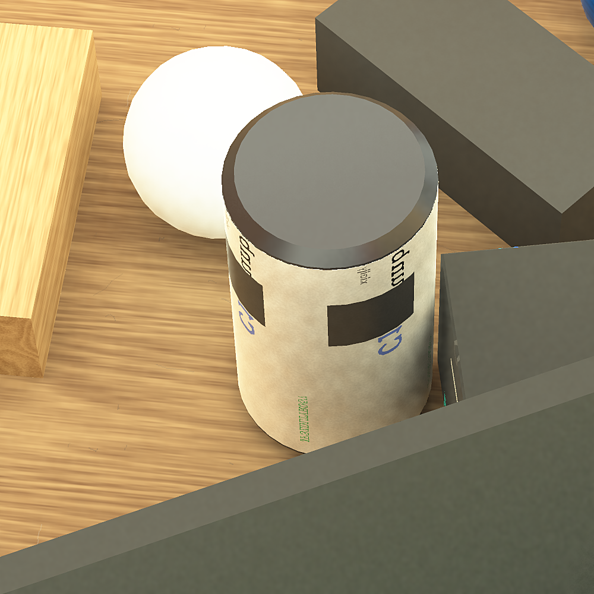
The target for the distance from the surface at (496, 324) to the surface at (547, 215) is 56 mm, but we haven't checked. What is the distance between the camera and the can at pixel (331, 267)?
The can at pixel (331, 267) sits about 787 mm away.

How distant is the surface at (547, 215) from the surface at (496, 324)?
Close to 74 mm.

